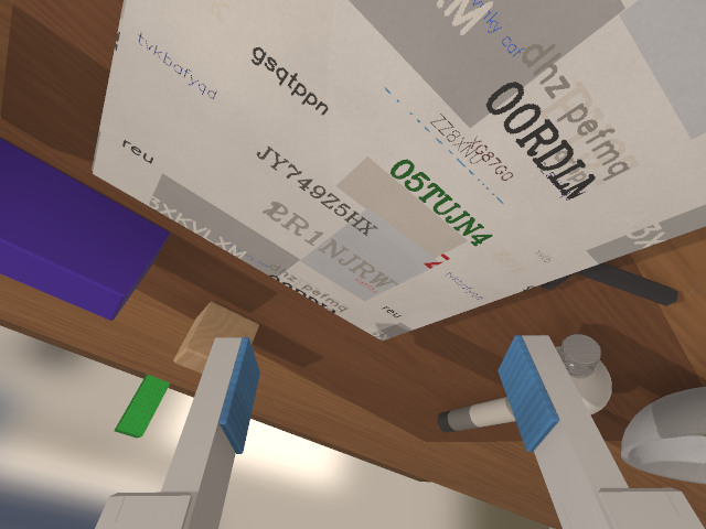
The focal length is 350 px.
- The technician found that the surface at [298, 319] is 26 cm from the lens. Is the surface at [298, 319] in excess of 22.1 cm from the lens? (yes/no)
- yes
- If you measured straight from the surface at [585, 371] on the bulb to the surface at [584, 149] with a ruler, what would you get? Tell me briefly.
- Straight line: 13.1 cm.
